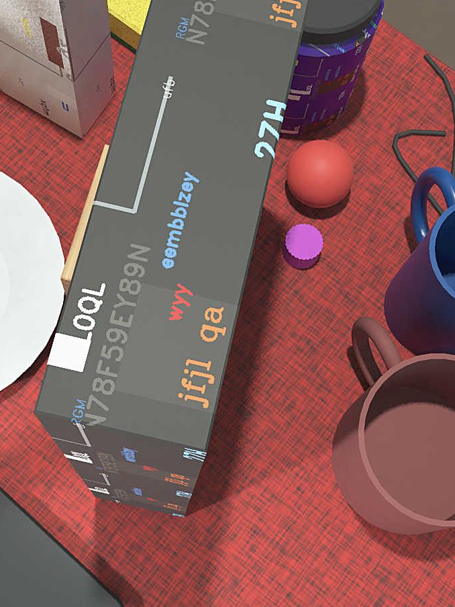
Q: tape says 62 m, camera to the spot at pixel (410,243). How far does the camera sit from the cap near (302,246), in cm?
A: 60 cm.
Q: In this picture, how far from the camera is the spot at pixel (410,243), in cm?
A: About 62 cm, going by the photo. Is 62 m a typo?
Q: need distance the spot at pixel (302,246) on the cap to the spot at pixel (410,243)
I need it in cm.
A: 8 cm.
